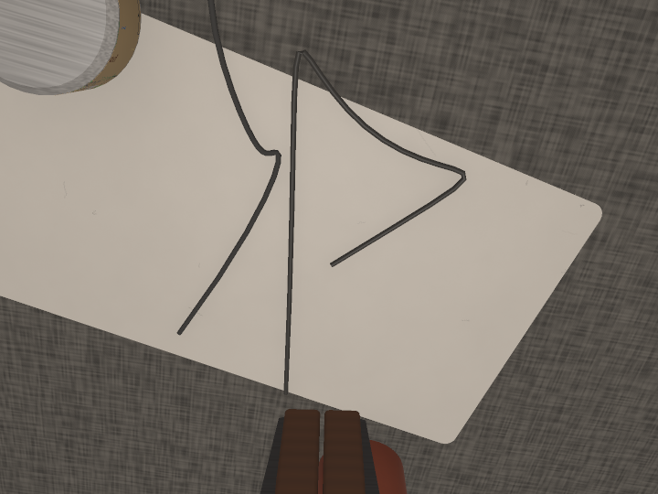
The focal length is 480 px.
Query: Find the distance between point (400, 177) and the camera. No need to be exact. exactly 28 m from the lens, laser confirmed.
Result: It looks closer to 28 cm, so I'd double-check that 28 m.
